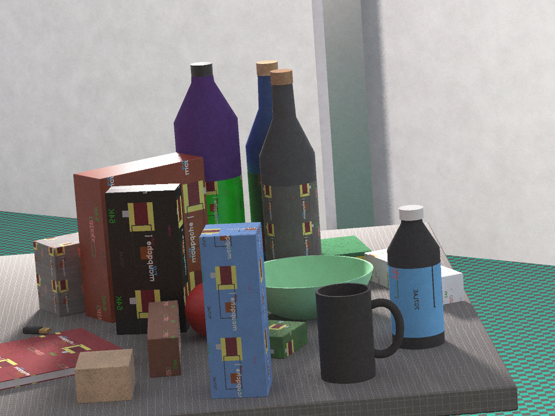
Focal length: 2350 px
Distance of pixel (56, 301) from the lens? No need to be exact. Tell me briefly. Estimated at 3.2 meters.
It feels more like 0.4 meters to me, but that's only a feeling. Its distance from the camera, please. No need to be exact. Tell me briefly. Roughly 3.2 meters from the viewpoint.
